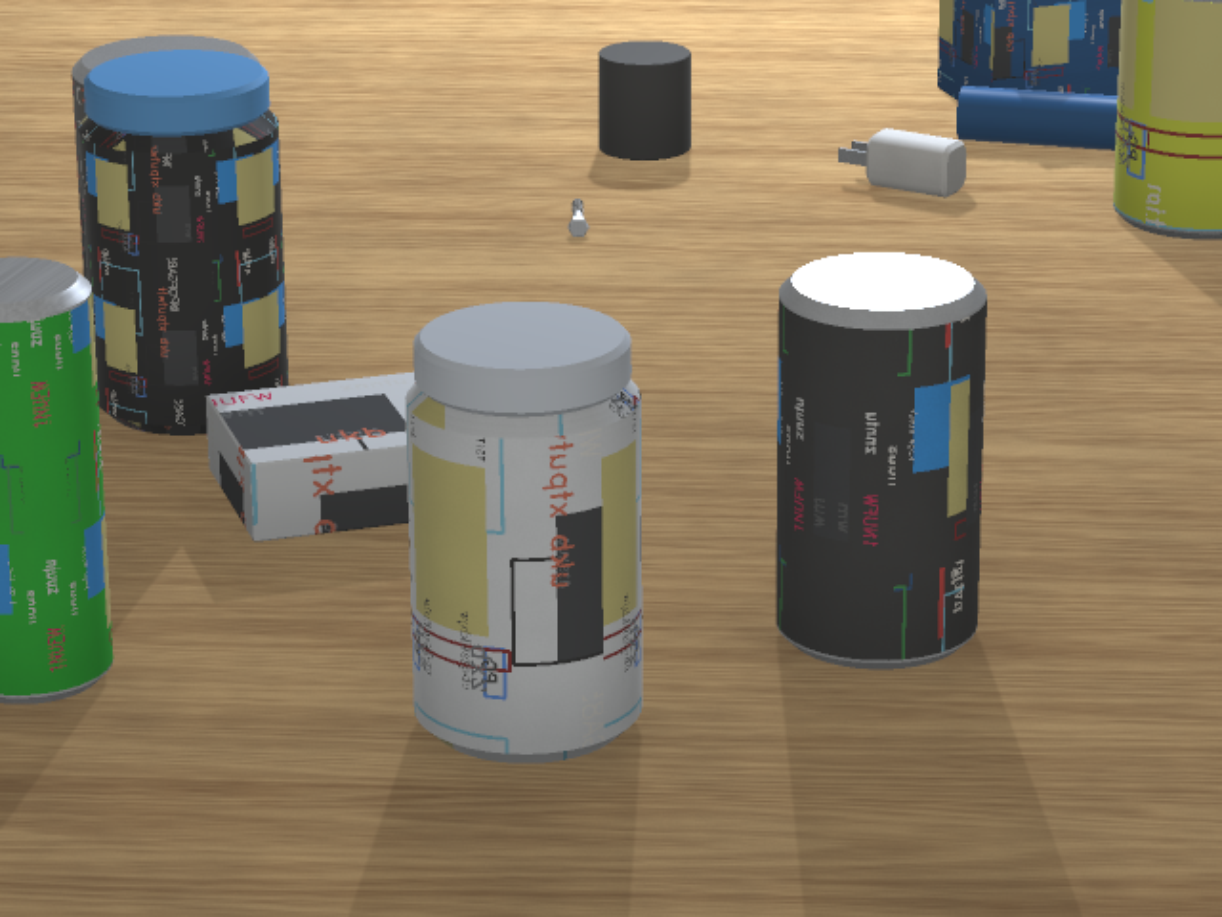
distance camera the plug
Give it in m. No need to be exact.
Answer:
1.7m
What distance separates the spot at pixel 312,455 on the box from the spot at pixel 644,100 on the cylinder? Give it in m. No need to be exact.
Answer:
0.5m
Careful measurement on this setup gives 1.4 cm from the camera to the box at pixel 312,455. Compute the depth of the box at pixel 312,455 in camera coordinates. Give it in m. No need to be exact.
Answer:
1.4 cm can't be right. It looks like about 1.4m.
